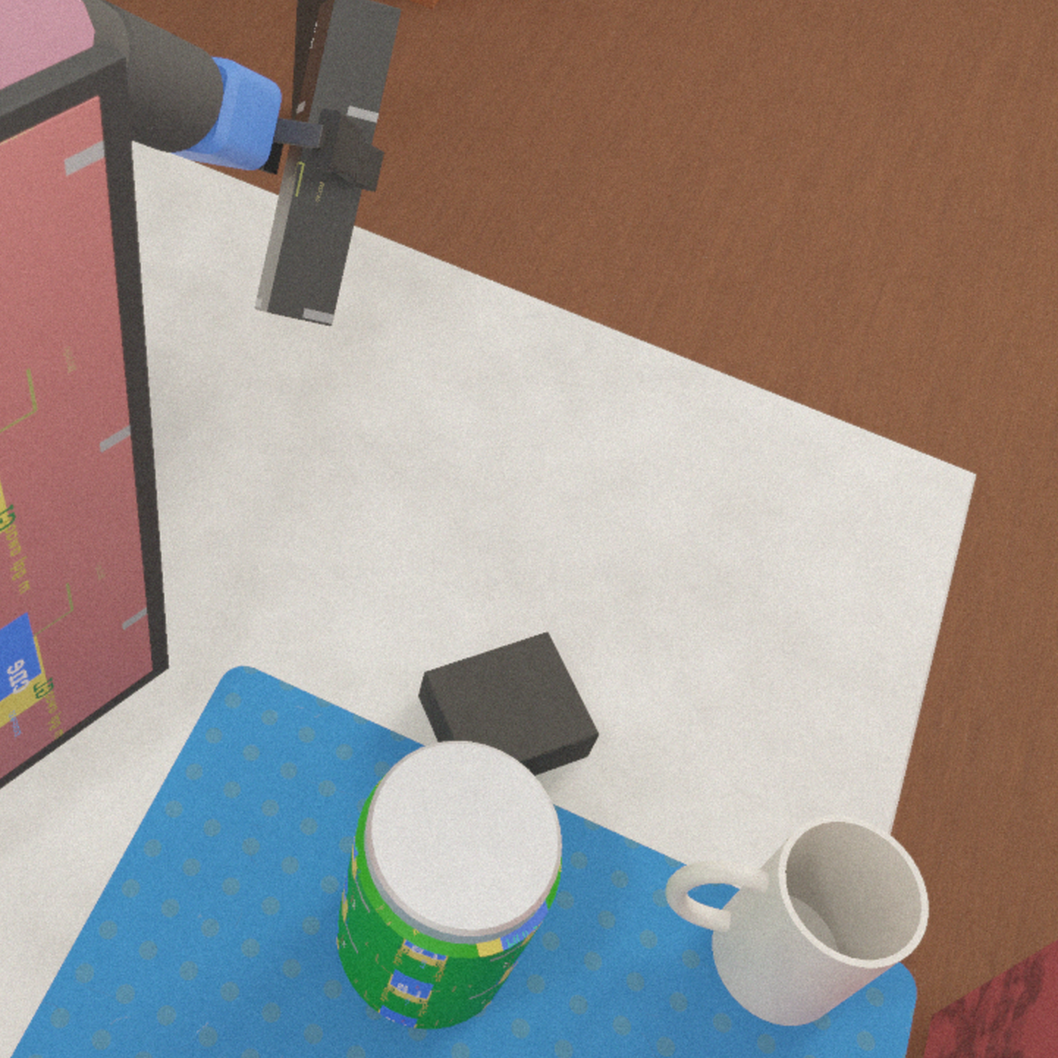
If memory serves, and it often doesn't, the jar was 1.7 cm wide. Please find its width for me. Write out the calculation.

Depth ≈ 58.2 cm
Endpoints: (348, 864), (549, 907)
Size in pixels = √((549 − 348)² + (907 − 864)²) = 206 px
Focal length ≈ 1410 px
Physical size = depth × size in pixels / focal length = 58.2 × 206 / 1410 = 8.5 cm
